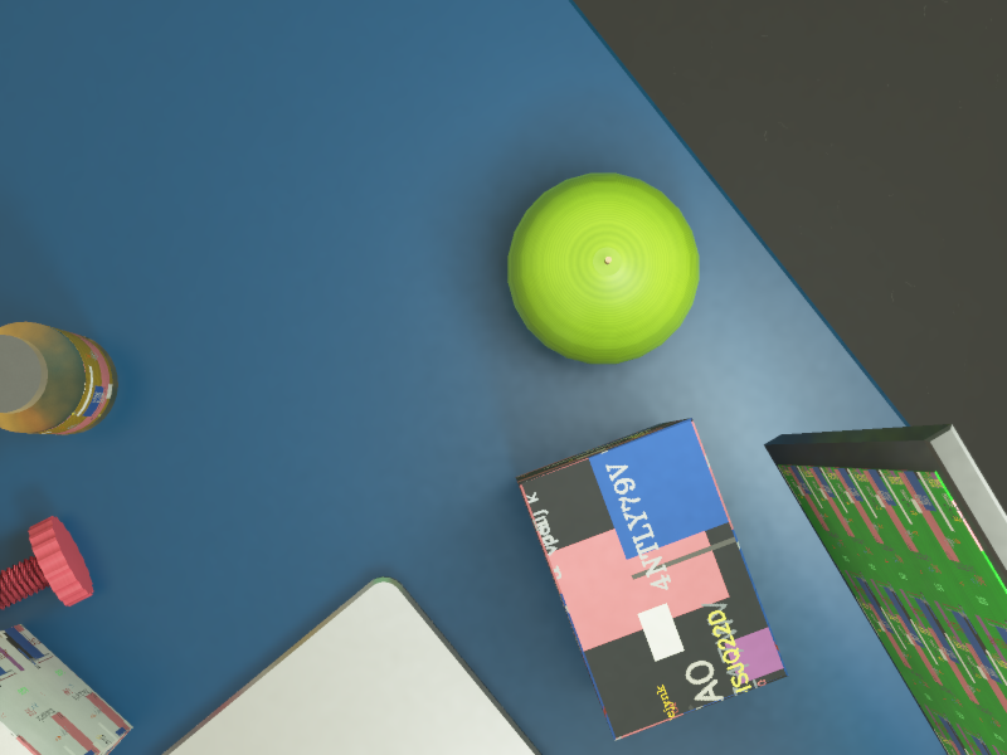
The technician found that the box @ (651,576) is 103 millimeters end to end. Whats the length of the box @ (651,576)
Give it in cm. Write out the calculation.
Actual size ≈ 10.3 cm (from the question)
No estimate is needed, so the answer is 10.3 cm.
